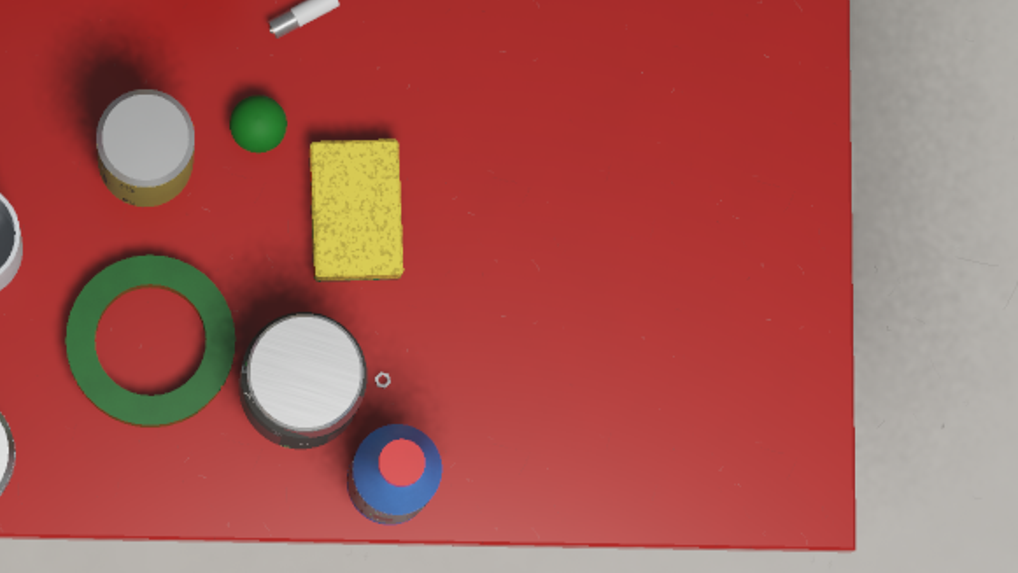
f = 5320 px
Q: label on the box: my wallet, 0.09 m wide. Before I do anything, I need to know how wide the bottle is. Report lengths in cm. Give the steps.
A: Depth ≈ 349.0 cm
Opposite edges: (356, 456), (433, 494)
Size in pixels = sqrt((433 - 356)^2 + (494 - 456)^2) = 86 px
True size = depth * size in pixels / focal length = 349.0 * 86 / 5320 = 5.6 cm
